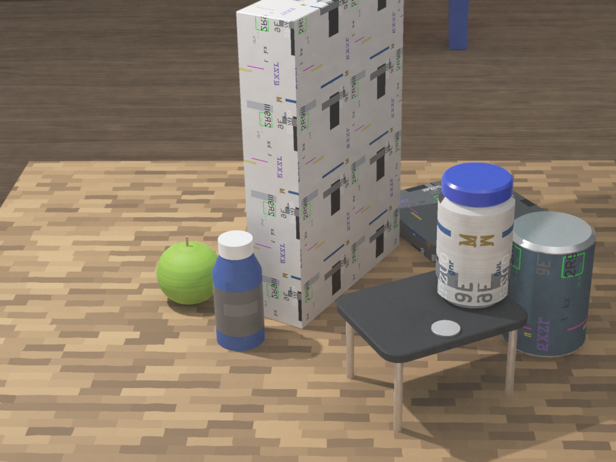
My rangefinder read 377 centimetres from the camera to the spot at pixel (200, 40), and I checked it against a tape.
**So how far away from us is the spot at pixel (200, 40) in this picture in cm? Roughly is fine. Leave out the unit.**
377

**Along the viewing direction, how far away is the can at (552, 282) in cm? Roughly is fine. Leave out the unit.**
97

